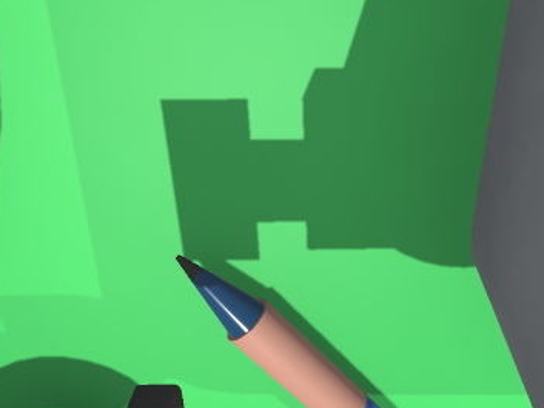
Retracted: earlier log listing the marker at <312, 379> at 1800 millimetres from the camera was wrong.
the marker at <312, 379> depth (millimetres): 161
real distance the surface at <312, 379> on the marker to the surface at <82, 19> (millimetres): 103
